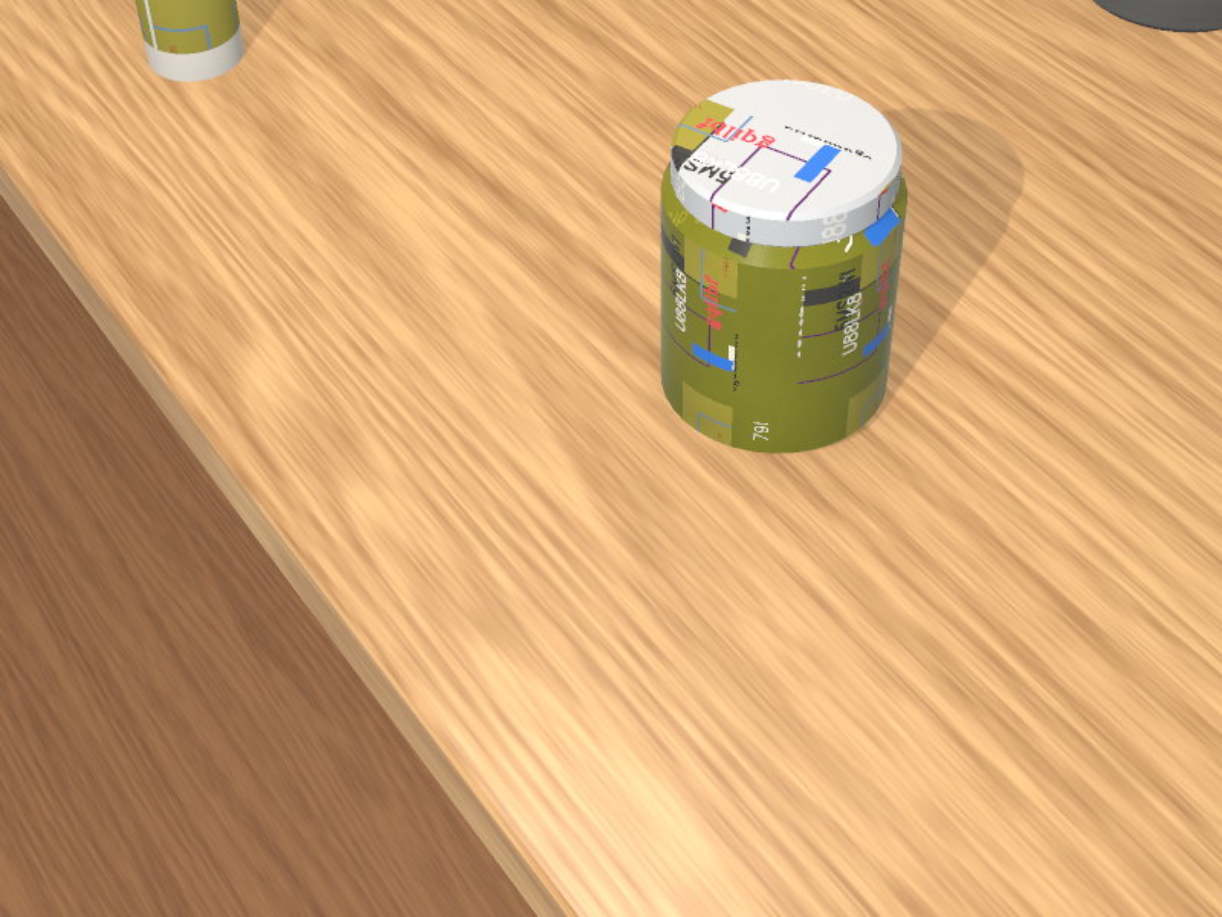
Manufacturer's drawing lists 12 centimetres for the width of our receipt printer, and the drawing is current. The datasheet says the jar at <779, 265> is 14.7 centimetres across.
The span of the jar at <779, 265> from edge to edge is 14.7 centimetres.
